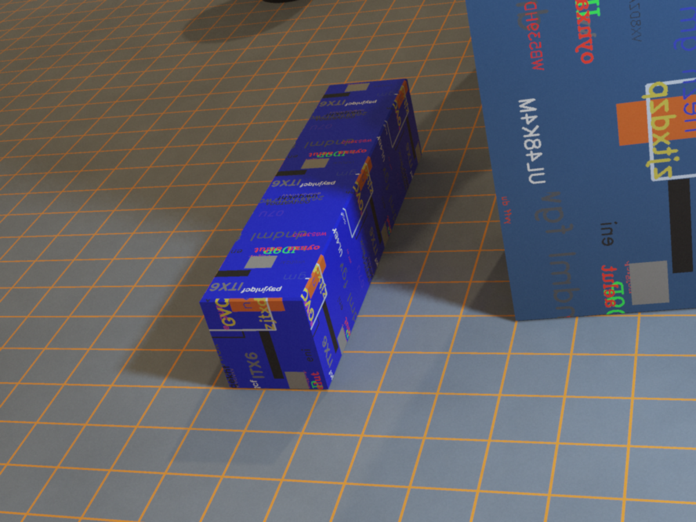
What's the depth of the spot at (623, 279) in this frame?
14.5 in.
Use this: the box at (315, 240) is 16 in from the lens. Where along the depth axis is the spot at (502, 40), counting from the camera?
13.5 in.
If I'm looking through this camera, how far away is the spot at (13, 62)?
31.8 in.
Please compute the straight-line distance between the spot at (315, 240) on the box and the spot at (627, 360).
4.9 in.
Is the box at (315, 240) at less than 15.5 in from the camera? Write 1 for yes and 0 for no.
0
